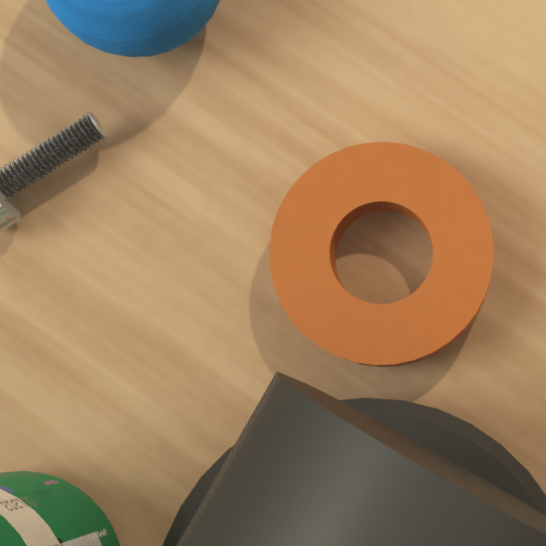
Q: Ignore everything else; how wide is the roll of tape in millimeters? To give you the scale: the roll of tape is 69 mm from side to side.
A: 69 mm
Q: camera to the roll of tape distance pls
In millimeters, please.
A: About 396 mm
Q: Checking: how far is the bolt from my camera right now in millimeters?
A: About 400 mm
